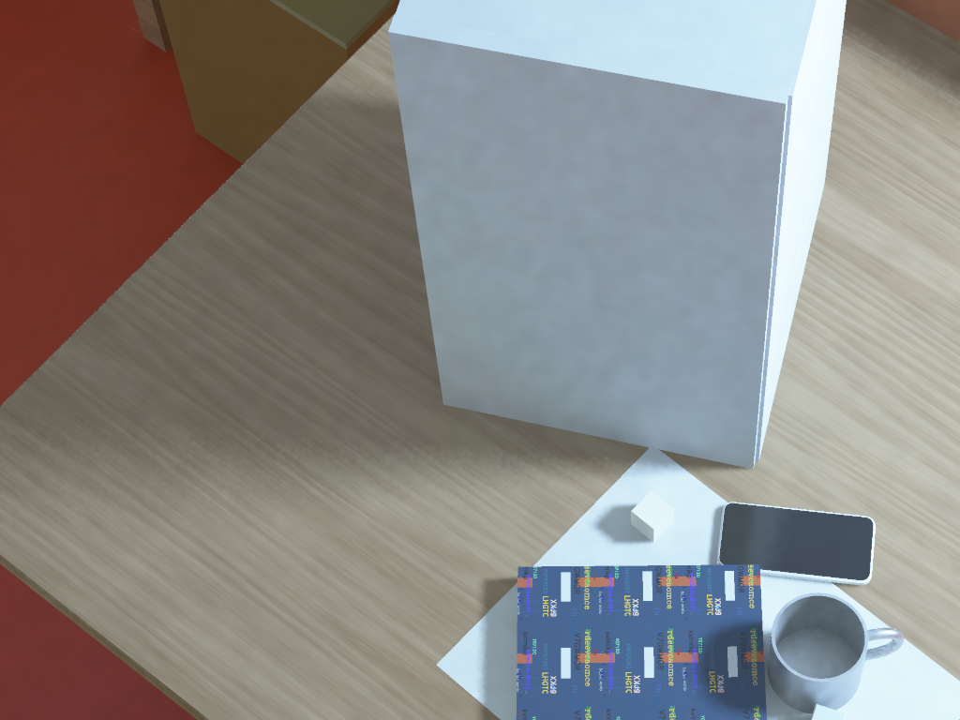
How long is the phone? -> 0.15 metres
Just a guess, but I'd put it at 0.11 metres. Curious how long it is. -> 0.15 metres
